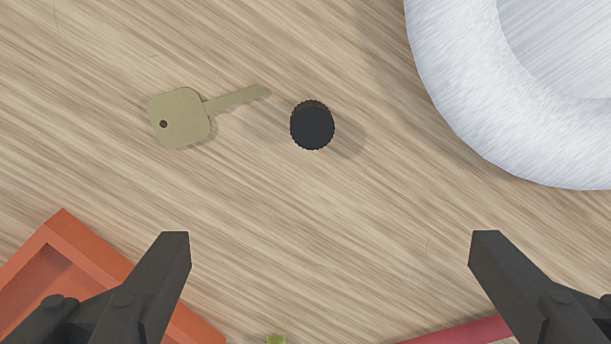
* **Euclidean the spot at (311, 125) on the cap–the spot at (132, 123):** 9.1 centimetres
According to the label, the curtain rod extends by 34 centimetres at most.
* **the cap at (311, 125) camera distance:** 20.3 centimetres
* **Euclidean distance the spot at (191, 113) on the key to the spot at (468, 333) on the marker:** 19.6 centimetres
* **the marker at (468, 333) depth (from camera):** 25.1 centimetres
